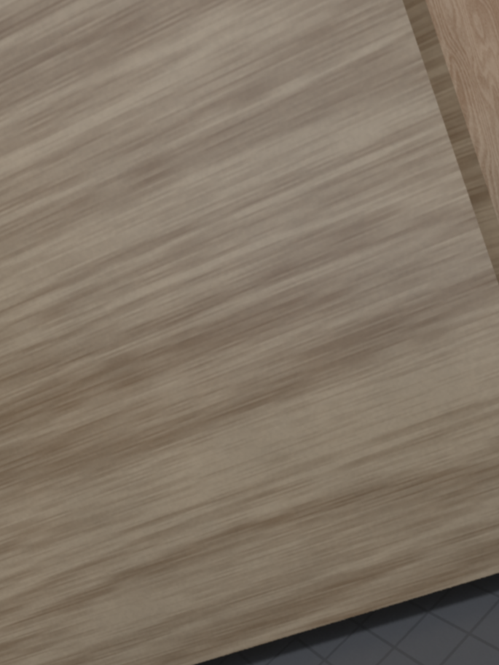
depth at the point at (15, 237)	4 inches
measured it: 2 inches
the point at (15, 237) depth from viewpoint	2 inches
